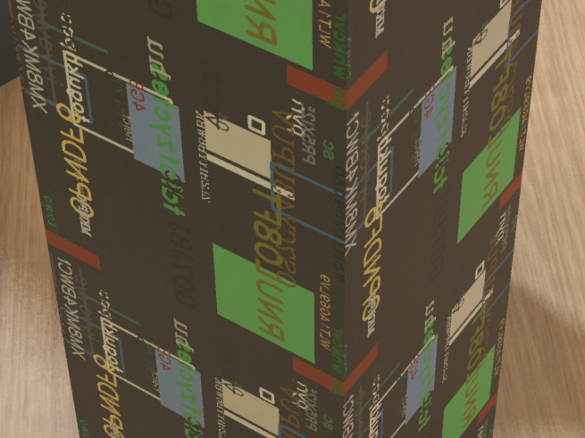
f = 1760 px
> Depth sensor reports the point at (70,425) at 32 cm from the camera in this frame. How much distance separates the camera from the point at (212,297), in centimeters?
24 centimeters.
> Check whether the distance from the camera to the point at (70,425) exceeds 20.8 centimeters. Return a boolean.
True
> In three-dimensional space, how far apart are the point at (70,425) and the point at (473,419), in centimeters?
7.5 centimeters.
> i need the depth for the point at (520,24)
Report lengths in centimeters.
23.6 centimeters.
